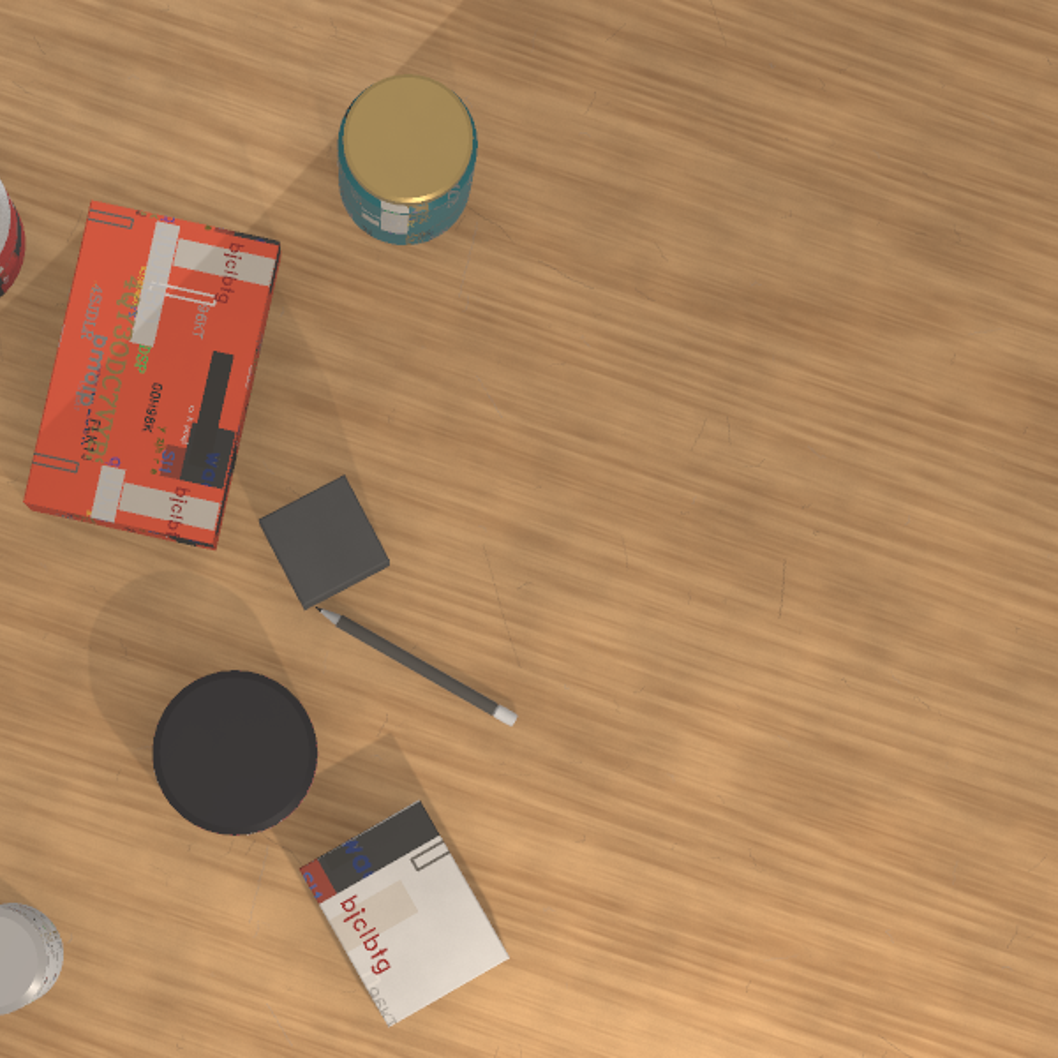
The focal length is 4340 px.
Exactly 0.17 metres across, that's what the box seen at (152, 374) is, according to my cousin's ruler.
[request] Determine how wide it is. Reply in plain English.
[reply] 0.17 metres wide.
